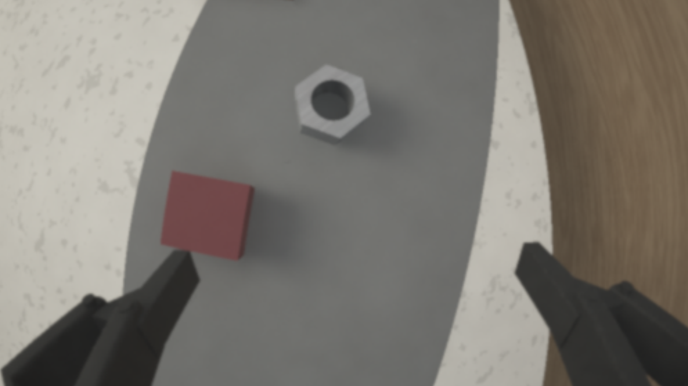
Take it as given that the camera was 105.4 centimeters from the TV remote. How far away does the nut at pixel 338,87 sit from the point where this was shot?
17.6 centimeters
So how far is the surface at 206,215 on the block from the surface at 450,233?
14.9 centimeters
